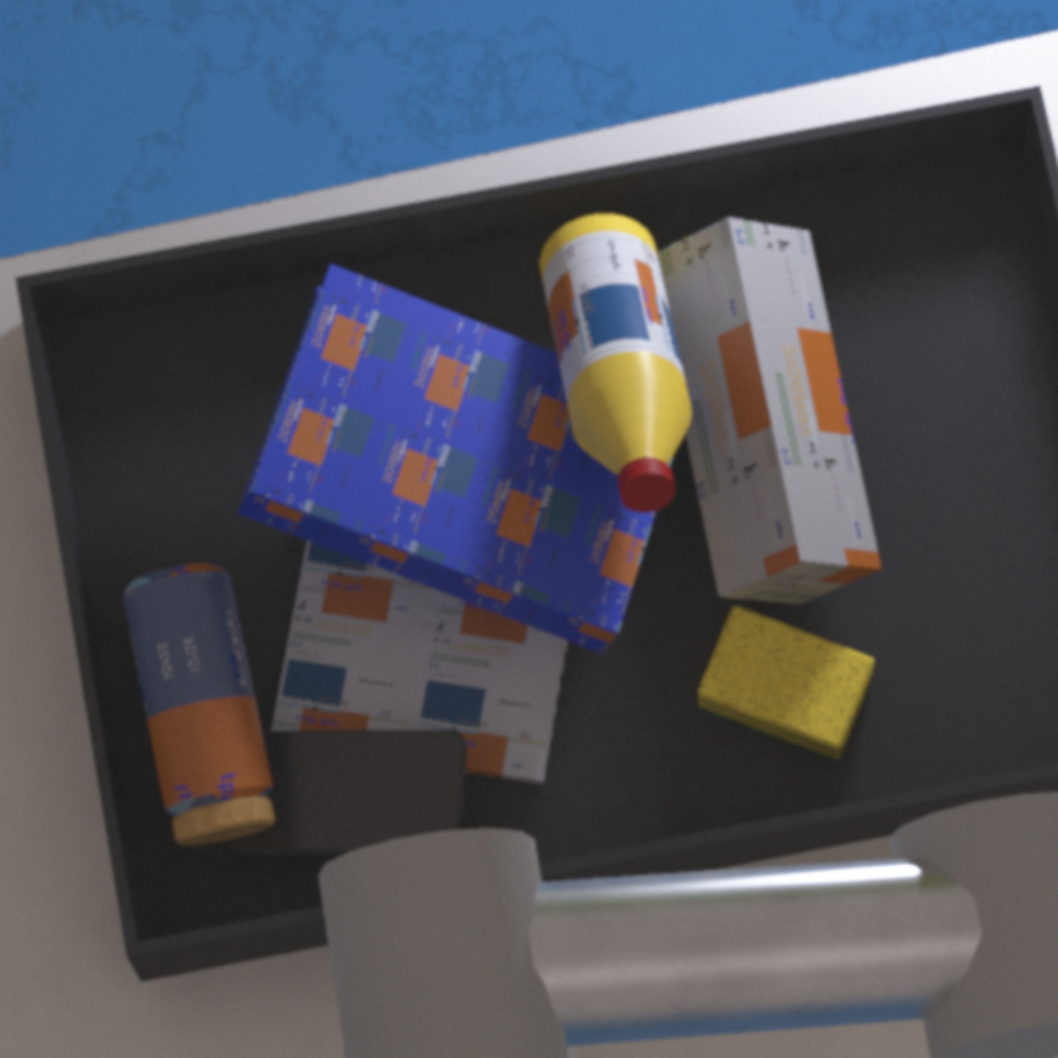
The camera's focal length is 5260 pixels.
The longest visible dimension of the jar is 0.5 feet.
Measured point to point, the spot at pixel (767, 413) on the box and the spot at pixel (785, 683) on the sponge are 0.5 feet apart.
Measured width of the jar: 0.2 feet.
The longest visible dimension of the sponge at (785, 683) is 0.3 feet.
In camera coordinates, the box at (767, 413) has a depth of 10.1 feet.
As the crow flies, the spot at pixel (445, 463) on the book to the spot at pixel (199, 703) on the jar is 0.7 feet.
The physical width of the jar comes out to 0.2 feet.
